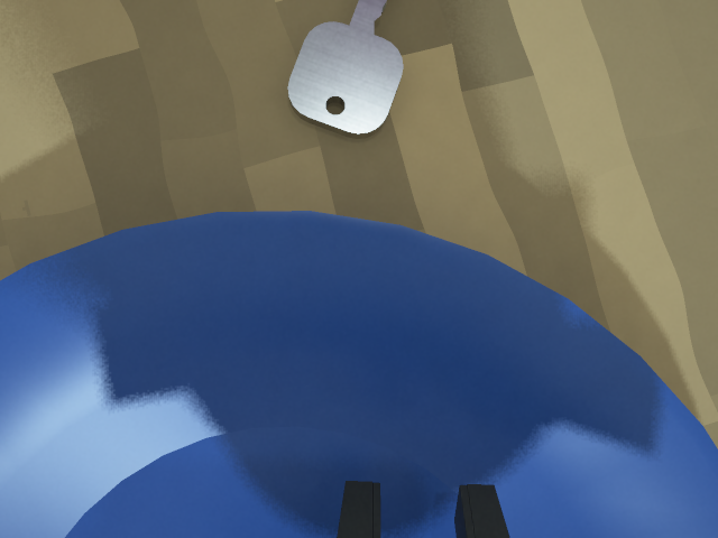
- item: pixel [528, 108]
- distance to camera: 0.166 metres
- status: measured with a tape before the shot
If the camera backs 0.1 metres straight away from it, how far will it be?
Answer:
0.266 metres.
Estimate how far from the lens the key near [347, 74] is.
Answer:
Around 0.159 metres.
